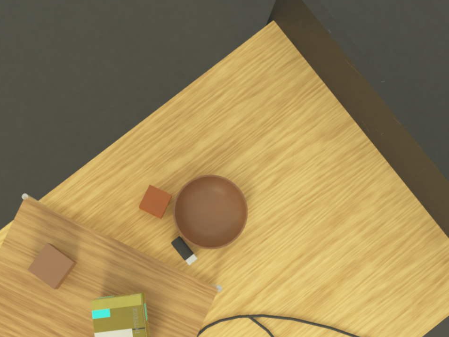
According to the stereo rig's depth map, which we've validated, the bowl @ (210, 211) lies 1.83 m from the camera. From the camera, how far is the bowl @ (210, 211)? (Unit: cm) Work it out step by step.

Depth = 183.0 cm (as stated)
Answer: 183.0 cm
